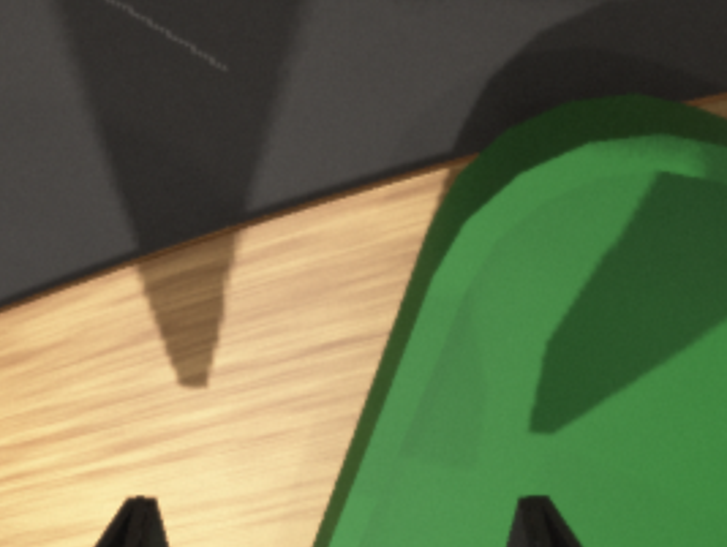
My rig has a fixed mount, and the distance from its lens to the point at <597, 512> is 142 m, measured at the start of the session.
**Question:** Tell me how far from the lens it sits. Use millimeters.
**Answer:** 142 m can't be right. It looks like about 142 mm.

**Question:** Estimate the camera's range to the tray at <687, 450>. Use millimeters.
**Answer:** approximately 133 mm

